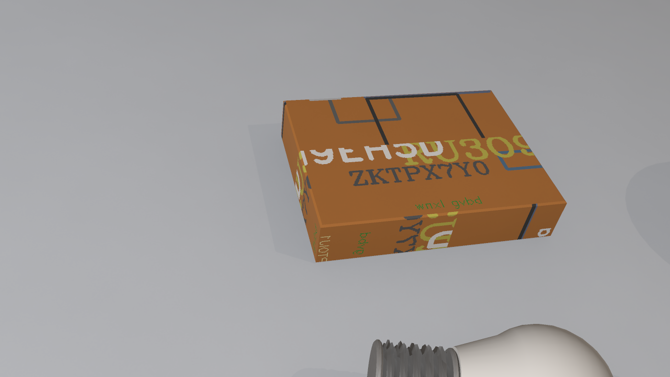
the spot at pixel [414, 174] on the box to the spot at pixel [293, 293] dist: 74 millimetres
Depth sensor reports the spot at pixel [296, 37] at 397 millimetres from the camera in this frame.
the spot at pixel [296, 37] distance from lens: 397 millimetres
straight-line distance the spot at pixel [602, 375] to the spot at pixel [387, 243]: 102 millimetres
